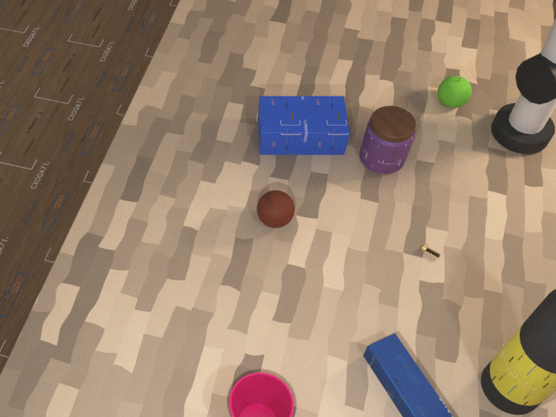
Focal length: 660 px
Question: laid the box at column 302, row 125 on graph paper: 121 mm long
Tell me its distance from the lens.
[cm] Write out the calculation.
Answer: True size ≈ 12.1 cm (your figure)
Opposite edges: (258, 125), (348, 125)
Size in pixels = 348 - 258 = 90 px
Depth = focal length * true size / size in pixels = 660 * 12.1 / 90 = 88.7 cm
